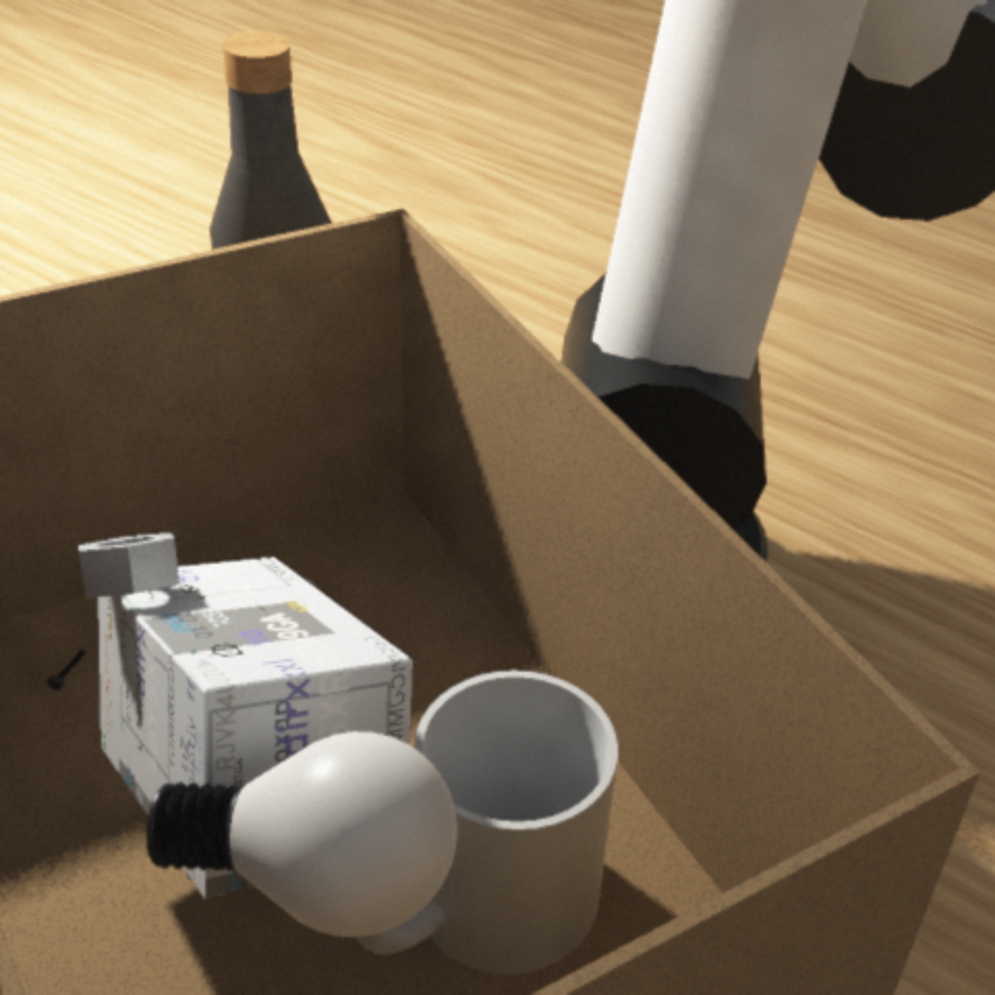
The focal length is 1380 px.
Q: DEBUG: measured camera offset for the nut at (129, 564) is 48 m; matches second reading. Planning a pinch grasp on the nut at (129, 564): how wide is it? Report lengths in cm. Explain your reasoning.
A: 48 m can't be right, so I'll go by the picture.
Depth ≈ 48.1 cm
Opposite edges: (125, 537), (133, 593)
Span in the image = sqrt((133 - 125)^2 + (593 - 537)^2) = 57 px
Real span = depth * span in the image / focal length = 48.1 * 57 / 1380 = 2.0 cm
